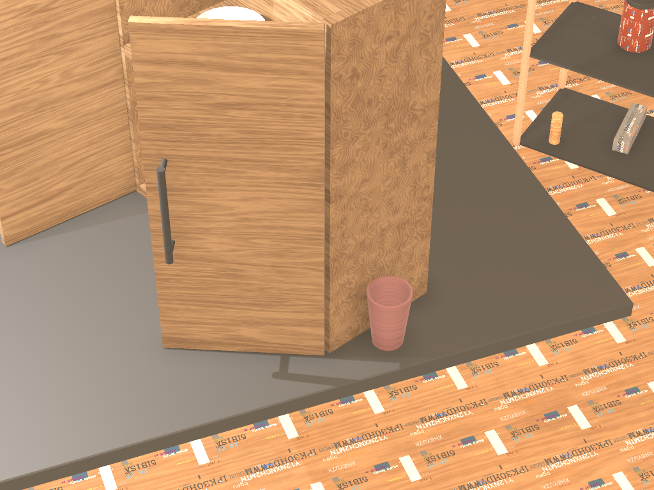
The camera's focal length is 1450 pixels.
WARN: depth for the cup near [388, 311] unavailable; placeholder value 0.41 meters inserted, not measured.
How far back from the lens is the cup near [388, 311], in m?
2.07 meters
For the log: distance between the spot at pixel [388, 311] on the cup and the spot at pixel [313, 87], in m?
0.41 meters
